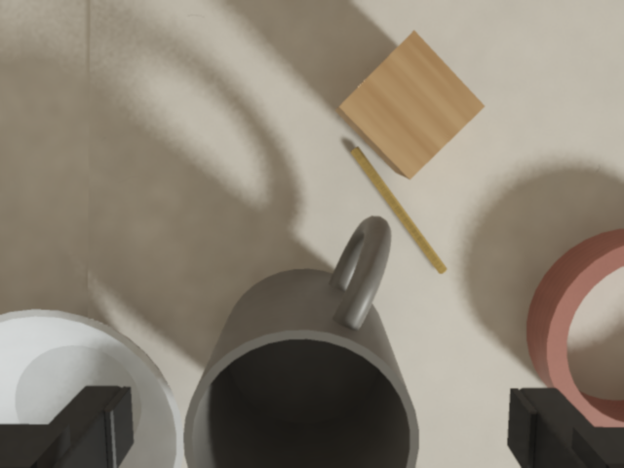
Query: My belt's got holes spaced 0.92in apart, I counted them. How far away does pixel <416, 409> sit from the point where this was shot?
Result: 10.8in
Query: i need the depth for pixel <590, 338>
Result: 10.6in
